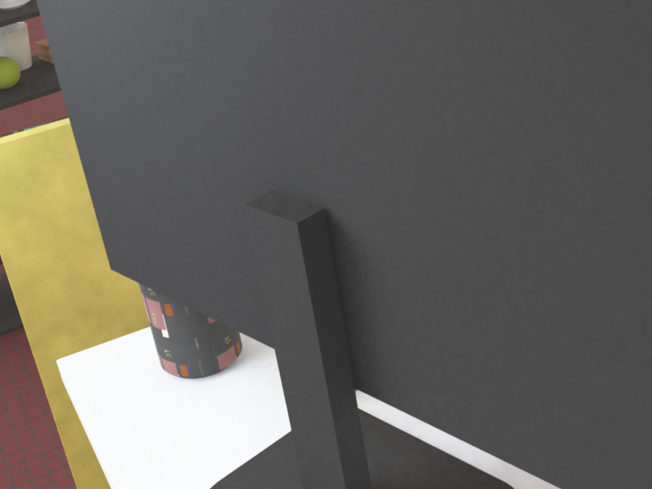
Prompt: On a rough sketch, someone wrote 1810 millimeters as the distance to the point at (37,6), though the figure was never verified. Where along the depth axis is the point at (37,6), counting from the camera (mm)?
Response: 2485

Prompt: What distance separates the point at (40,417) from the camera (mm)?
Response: 2343

